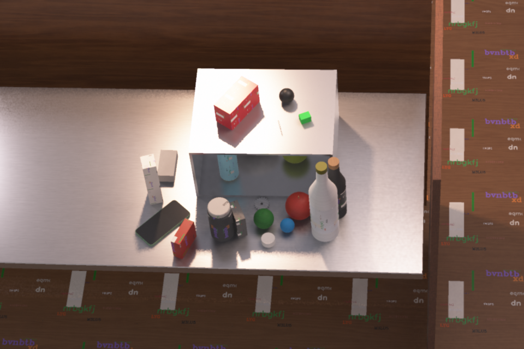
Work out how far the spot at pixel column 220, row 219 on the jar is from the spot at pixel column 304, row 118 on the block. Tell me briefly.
Roughly 0.36 m in a straight line.

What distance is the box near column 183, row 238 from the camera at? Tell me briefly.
The depth is 4.4 m.

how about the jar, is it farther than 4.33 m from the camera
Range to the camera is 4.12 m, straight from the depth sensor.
No

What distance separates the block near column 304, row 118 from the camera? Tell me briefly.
Depth: 4.15 m.

